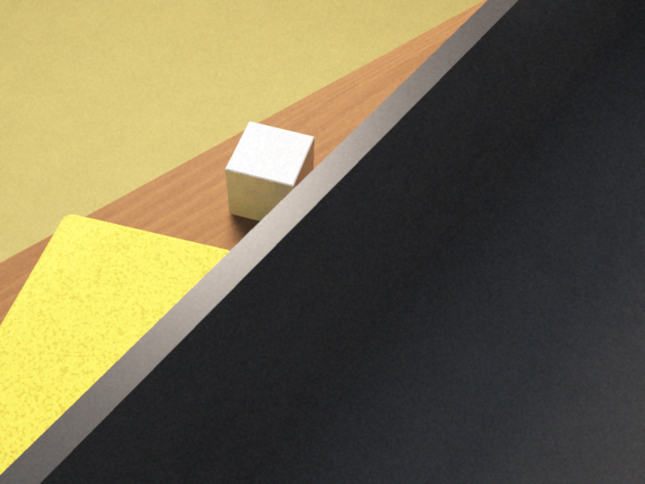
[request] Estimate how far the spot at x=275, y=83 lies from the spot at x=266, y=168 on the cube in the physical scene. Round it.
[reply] Just about 98 centimetres.
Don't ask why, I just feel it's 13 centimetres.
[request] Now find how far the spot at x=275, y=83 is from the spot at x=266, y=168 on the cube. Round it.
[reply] Looks like 98 centimetres.
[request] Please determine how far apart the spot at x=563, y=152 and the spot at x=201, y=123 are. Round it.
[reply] It's about 91 centimetres.
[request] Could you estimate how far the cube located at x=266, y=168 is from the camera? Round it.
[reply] Looks like 34 centimetres.
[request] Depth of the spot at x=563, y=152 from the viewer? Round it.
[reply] It's about 39 centimetres away.
